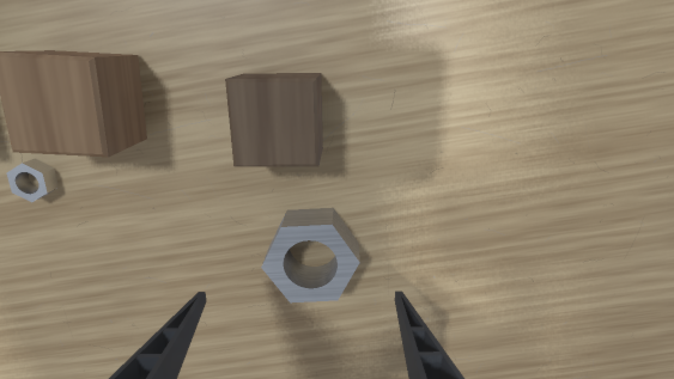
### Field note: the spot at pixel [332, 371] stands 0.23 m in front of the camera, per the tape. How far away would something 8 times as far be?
1.84 m.

